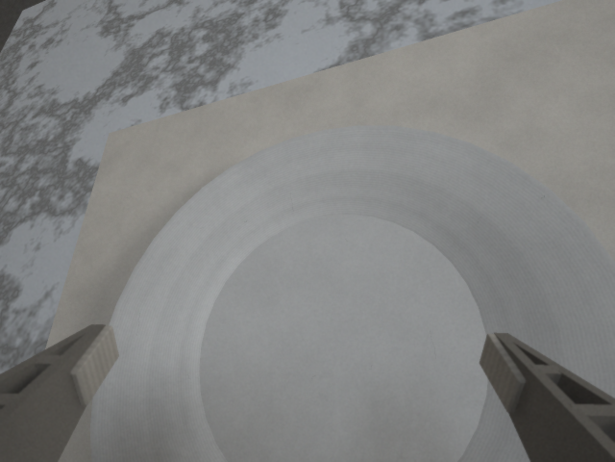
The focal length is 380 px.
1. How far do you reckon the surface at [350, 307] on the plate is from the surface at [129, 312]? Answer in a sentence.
Measured point to point, the surface at [350, 307] on the plate and the surface at [129, 312] are 0.12 m apart.
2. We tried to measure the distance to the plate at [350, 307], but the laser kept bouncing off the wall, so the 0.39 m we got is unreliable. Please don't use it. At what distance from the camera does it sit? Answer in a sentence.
The plate at [350, 307] has a depth from the camera of 0.19 m.
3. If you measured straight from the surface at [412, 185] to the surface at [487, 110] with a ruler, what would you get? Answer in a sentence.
A straight line from the surface at [412, 185] to the surface at [487, 110] would be 0.07 m long.
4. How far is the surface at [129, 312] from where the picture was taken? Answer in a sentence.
The distance between the lens and the surface at [129, 312] is 0.21 m.
